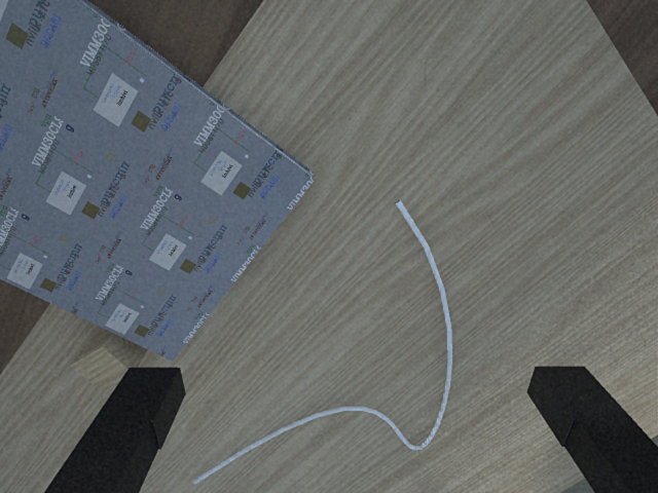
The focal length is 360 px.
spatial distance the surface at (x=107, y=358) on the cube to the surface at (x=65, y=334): 0.044 metres
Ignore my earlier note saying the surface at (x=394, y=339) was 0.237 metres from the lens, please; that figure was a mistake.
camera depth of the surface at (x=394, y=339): 0.243 metres
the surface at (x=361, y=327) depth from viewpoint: 0.237 metres
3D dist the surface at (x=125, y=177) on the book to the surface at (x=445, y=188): 0.163 metres
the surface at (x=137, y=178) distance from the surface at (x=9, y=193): 0.06 metres
